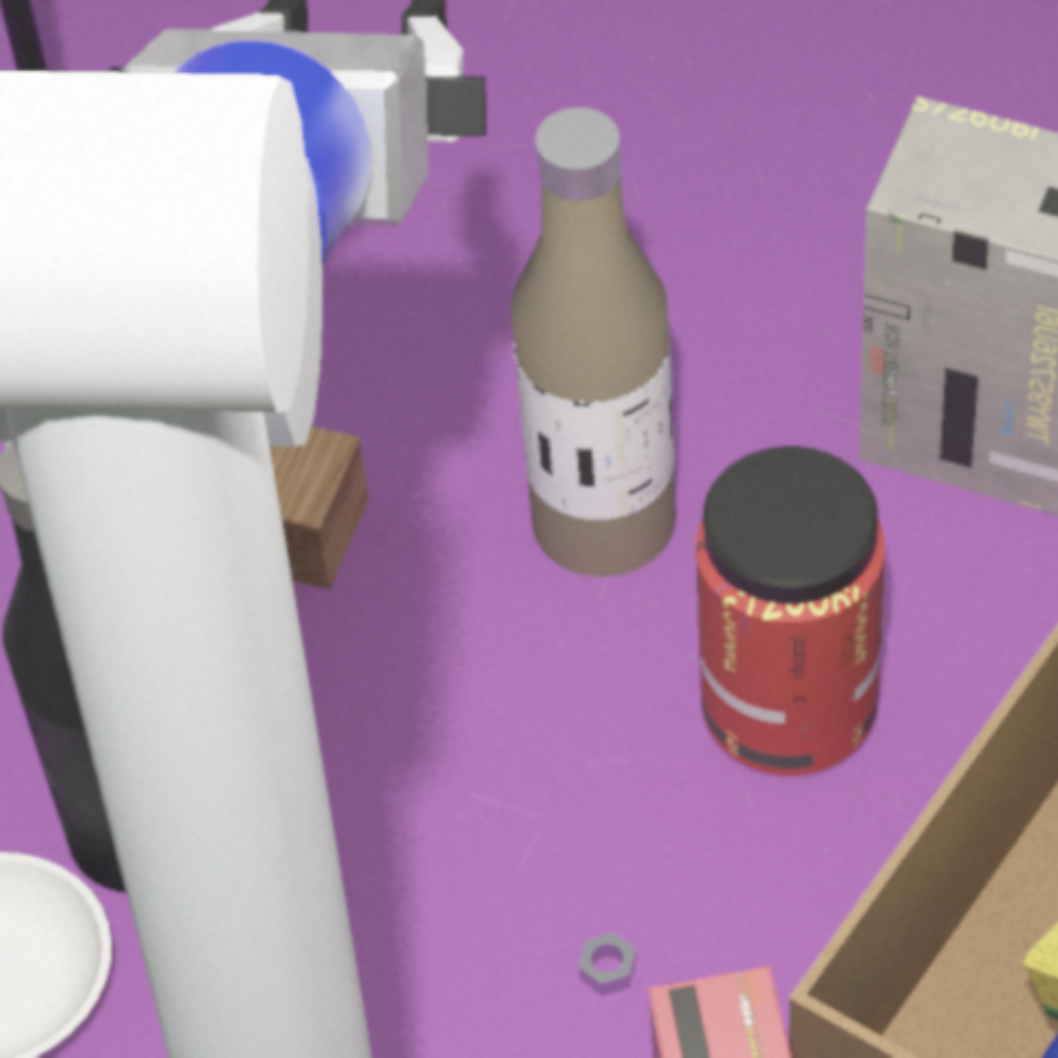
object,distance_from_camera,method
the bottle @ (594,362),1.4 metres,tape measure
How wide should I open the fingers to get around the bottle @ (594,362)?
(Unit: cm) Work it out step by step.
Distance = 140.0 cm (as stated)
Opposite edges: (513, 347), (669, 338)
Span in the image = √((669 - 513)² + (347 - 338)²) = 156 px
Focal length ≈ 3420 px
Actual span = distance × span in the image / focal length = 140.0 × 156 / 3420 = 6.4 cm
